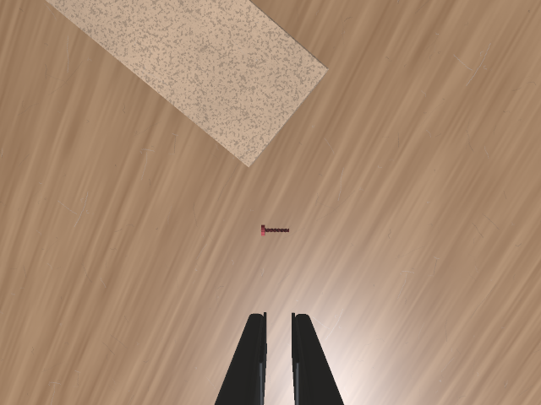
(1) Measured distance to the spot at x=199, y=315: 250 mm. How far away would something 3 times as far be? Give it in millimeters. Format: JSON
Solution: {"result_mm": 750}
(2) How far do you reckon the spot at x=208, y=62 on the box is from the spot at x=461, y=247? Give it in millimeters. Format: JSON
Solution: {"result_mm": 193}
